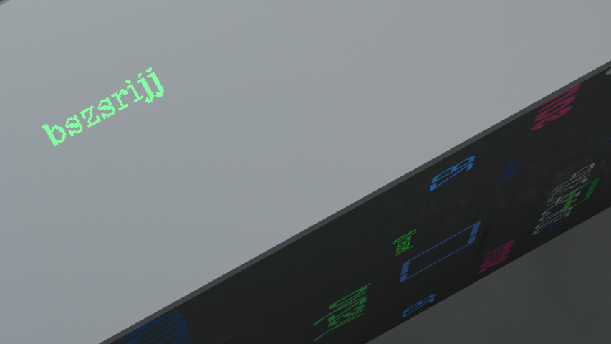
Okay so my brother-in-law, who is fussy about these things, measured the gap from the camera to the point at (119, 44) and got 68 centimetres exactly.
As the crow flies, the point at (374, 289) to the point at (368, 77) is 17 centimetres.
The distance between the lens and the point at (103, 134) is 68 centimetres.
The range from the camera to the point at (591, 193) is 91 centimetres.
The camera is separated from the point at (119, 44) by 68 centimetres.
